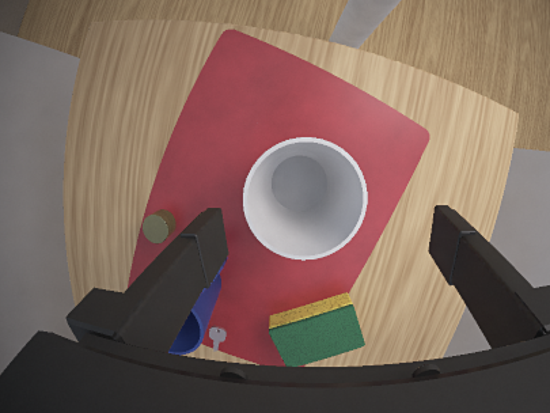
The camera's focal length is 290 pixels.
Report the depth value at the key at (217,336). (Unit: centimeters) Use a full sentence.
In camera coordinates, the key at (217,336) has a depth of 32.5 centimetres.

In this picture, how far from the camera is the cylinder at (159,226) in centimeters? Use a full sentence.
Relative to the camera, the cylinder at (159,226) sits at a depth of 27.4 centimetres.

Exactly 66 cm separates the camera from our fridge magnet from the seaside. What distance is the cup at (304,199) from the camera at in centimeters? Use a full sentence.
The depth of the cup at (304,199) is 28.5 centimetres.

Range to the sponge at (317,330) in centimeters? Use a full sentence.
The depth of the sponge at (317,330) is 28.7 centimetres.

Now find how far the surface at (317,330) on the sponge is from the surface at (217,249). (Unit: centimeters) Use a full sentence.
The segment joining the surface at (317,330) on the sponge and the surface at (217,249) has a length of 21.2 centimetres.

